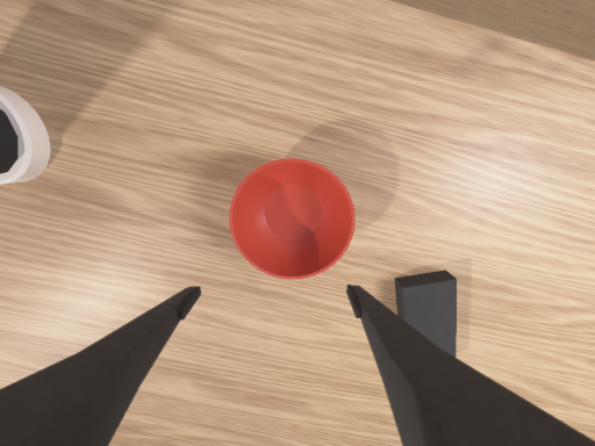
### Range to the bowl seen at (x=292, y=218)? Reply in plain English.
Somewhere near 247 mm.

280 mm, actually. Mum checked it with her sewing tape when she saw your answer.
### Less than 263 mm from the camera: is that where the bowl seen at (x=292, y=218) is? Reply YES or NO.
NO

